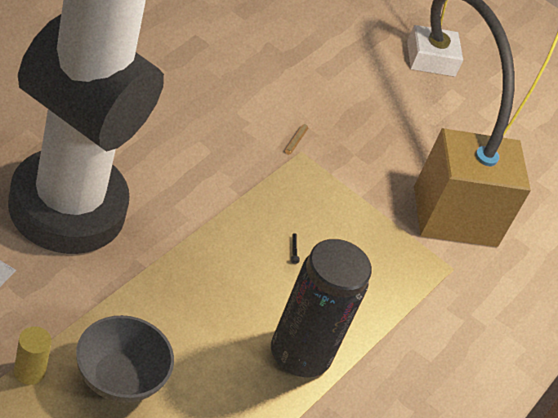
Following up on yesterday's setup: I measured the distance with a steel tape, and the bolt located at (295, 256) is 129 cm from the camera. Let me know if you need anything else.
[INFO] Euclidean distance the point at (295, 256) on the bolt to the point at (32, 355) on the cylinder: 30 cm.
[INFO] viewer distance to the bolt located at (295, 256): 129 cm.
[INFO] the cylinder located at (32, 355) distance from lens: 110 cm.
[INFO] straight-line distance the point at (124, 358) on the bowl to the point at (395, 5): 64 cm.
